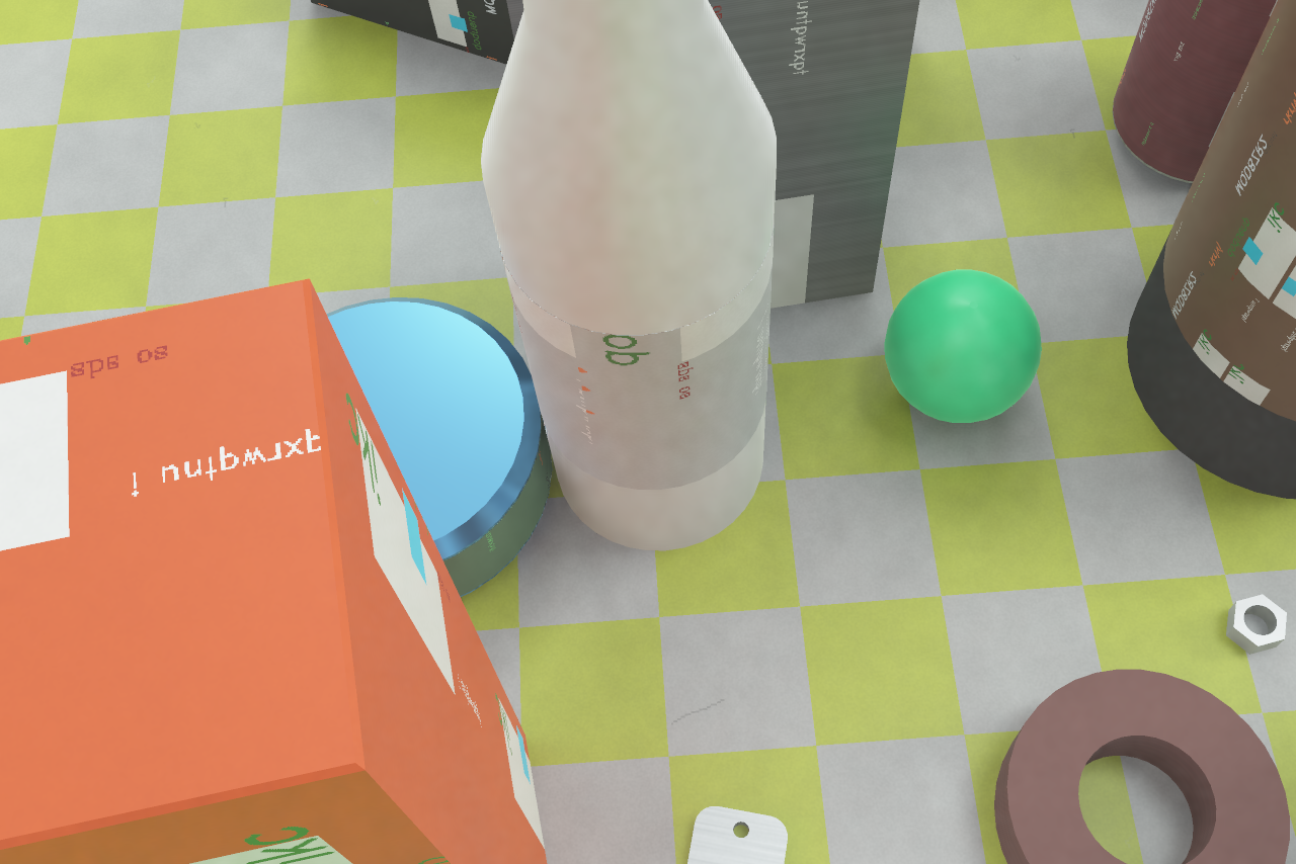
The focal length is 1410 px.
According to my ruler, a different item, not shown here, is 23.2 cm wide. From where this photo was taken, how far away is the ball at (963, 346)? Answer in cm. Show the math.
Actual span ≈ 4.2 cm
Edge pixels: (884, 346), (1041, 346)
Apparent span = 1041 - 884 = 157 px
Depth = focal length * actual span / apparent span = 1410 * 4.2 / 157 = 37.7 cm
